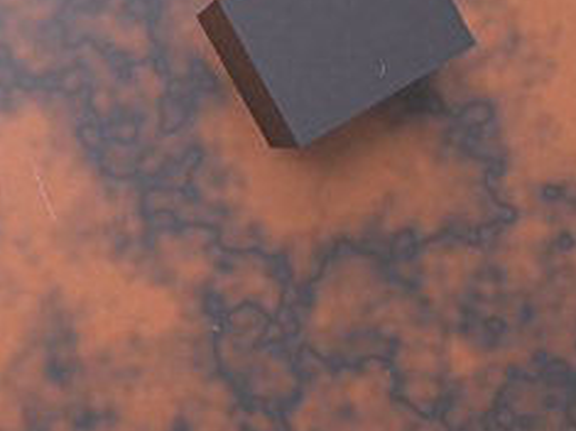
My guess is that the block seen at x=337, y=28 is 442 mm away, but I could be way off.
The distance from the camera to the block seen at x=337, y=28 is 282 mm.
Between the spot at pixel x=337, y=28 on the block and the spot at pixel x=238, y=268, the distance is 78 mm.
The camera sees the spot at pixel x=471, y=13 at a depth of 330 mm.
